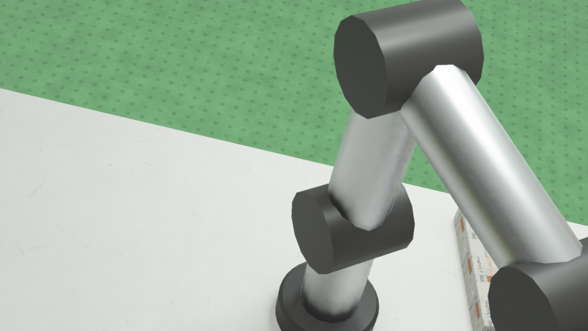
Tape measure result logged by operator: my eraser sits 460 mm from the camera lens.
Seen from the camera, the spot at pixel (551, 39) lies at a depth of 2863 mm.
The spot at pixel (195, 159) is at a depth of 1269 mm.
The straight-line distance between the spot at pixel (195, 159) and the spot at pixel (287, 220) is 148 mm.
